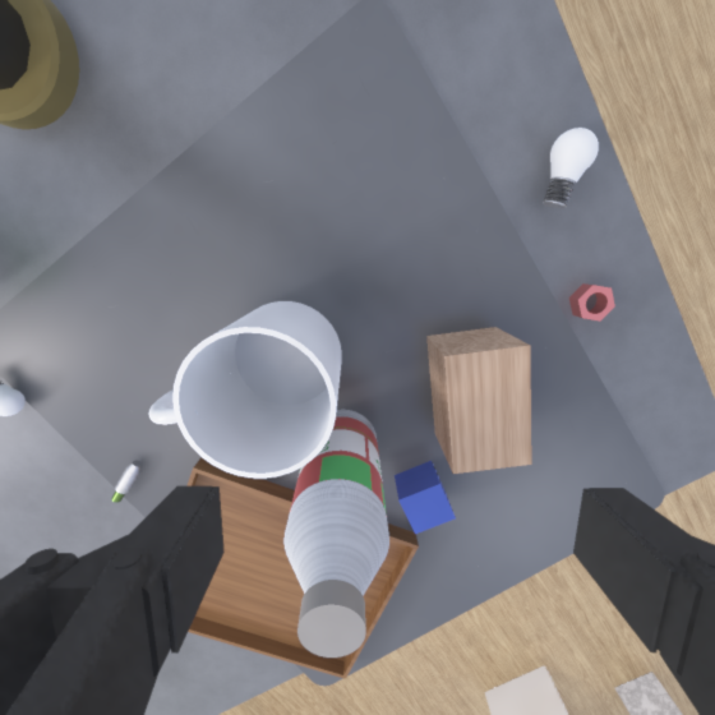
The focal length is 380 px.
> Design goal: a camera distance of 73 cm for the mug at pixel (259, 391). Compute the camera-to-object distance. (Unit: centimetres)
31.9 cm.
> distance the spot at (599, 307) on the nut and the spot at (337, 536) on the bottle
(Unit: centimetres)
26.3 cm.
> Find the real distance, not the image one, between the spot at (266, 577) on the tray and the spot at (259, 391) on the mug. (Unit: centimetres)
19.3 cm.
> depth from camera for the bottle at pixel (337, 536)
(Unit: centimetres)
19.5 cm.
